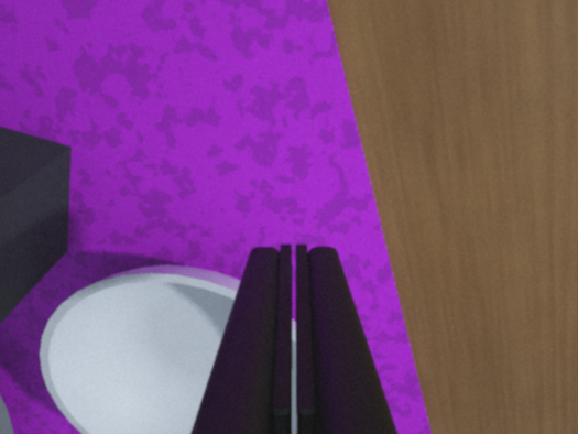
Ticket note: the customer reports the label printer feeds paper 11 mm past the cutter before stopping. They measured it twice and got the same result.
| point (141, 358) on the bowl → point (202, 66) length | 119 mm |
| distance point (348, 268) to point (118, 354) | 95 mm |
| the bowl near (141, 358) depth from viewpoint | 199 mm |
